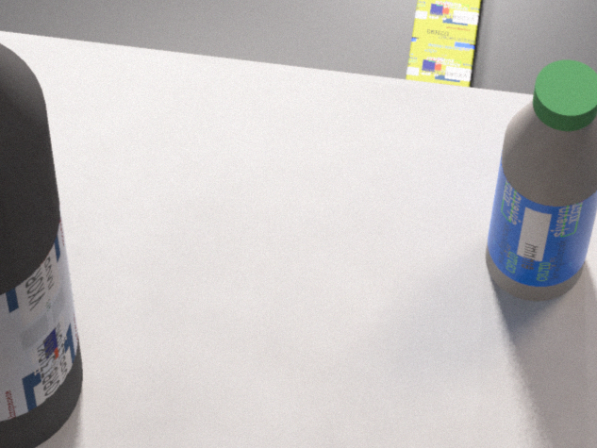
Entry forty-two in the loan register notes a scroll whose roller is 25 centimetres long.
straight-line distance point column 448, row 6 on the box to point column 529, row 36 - 7.6 centimetres.
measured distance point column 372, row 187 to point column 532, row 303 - 10.3 centimetres.
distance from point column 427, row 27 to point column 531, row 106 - 71.9 centimetres.
